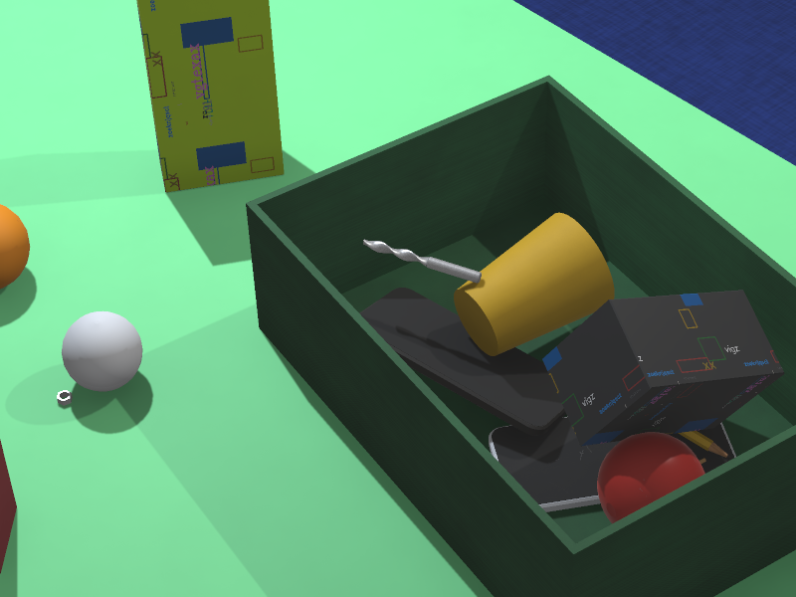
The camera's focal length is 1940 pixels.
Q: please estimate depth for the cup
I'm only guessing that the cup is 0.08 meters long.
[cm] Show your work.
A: True size ≈ 11.0 cm
Opposite edges: (470, 336), (597, 246)
Size in pixels = √((597 − 470)² + (336 − 246)²) = 156 px
Depth = focal length × true size / size in pixels = 1940 × 11.0 / 156 = 136.8 cm
